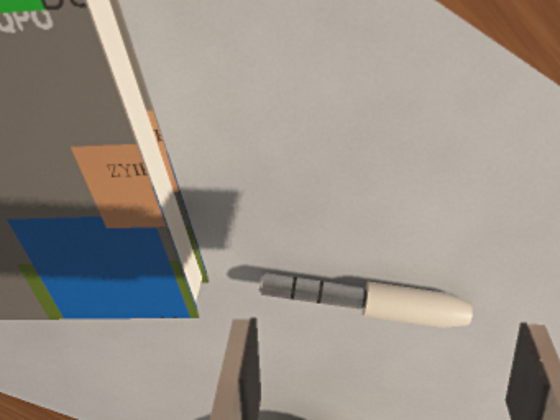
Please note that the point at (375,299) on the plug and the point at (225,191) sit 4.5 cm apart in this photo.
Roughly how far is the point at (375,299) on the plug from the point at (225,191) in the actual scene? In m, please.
0.045
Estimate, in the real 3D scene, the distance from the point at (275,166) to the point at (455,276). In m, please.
0.054
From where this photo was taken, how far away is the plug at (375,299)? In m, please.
0.16
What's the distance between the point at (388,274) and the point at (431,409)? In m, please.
0.063
